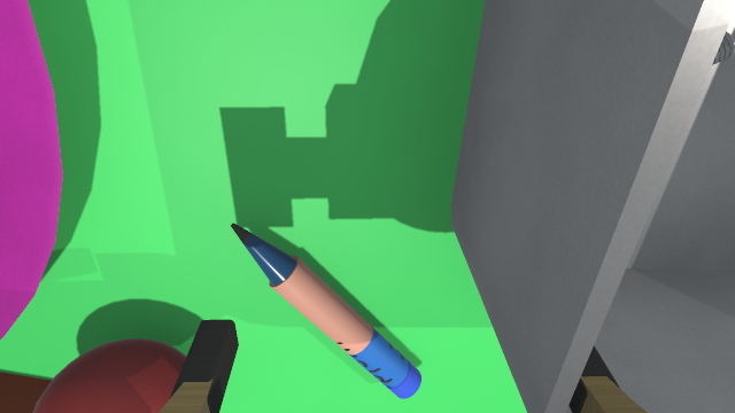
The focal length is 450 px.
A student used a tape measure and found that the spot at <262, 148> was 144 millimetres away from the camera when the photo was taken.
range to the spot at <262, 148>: 144 millimetres
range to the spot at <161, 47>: 128 millimetres
